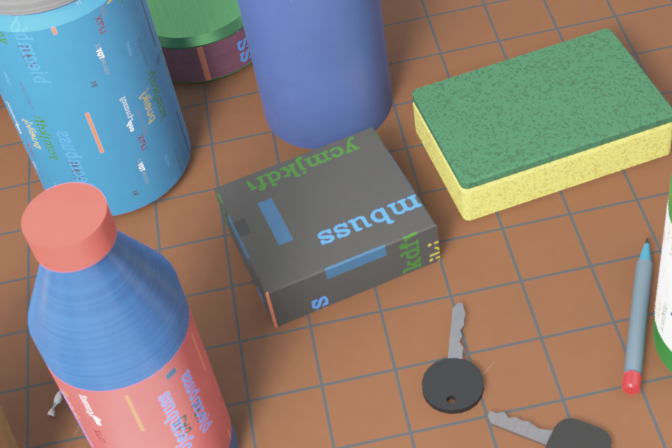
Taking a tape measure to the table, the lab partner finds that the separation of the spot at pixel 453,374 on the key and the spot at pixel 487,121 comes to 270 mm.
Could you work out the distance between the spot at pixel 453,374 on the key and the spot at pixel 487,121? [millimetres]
Straight line: 270 mm.
